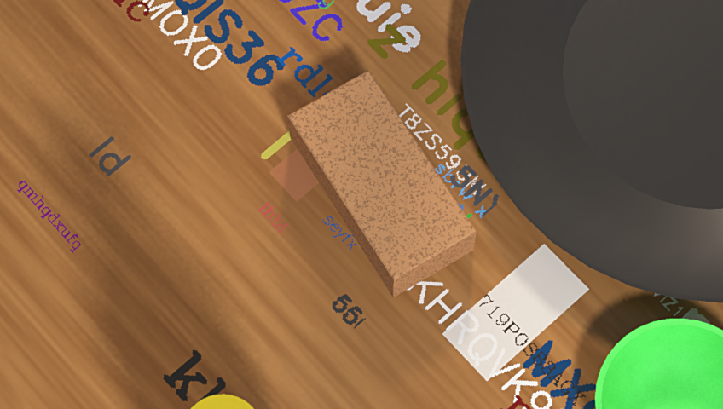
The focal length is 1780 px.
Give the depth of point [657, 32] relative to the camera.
About 944 mm.
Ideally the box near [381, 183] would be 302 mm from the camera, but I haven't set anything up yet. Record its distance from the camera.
About 887 mm.
